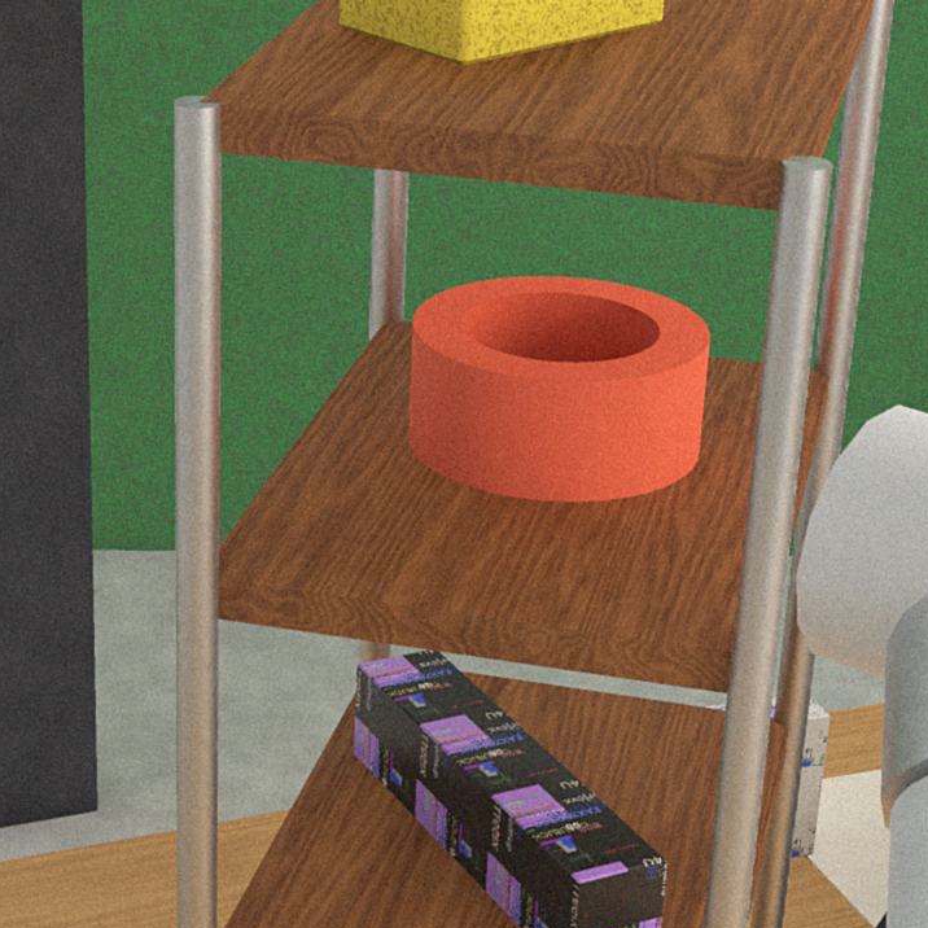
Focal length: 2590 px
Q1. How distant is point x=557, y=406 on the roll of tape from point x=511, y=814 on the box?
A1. 6.4 inches

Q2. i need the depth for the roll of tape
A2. 37.2 inches

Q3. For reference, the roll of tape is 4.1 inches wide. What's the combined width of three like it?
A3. 12.3 inches

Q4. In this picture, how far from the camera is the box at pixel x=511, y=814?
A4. 37 inches

